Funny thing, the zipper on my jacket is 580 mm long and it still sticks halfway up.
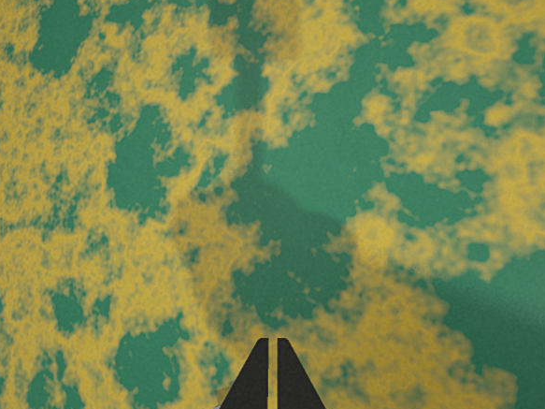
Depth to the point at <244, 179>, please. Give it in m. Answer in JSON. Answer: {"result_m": 0.24}
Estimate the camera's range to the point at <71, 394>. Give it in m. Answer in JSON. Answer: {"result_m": 0.274}
